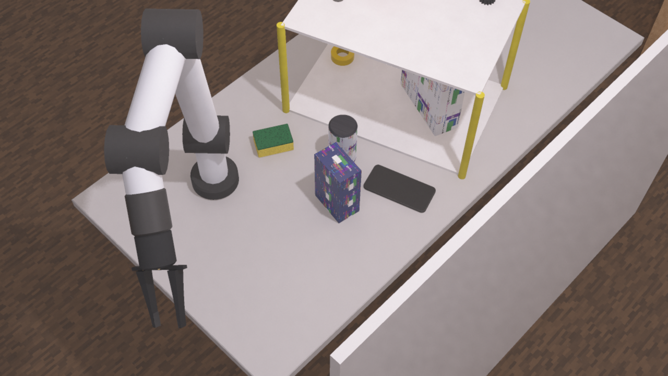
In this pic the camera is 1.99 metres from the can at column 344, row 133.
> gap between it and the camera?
1.99 metres.
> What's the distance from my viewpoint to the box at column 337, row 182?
1.87 metres.
